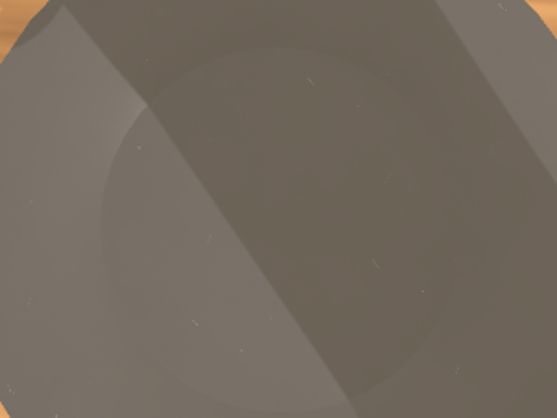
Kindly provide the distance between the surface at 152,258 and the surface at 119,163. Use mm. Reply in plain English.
The 3D distance between the surface at 152,258 and the surface at 119,163 comes to 31 mm.

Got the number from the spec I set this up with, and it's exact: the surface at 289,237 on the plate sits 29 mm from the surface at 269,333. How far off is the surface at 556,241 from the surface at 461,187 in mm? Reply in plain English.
From the surface at 461,187 to the surface at 556,241 it is 29 mm.

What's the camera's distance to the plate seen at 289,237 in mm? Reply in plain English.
The z-distance from the camera to the plate seen at 289,237 is 232 mm.

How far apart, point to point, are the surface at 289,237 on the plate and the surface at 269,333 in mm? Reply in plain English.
Straight-line distance, the surface at 289,237 on the plate to the surface at 269,333: 29 mm.

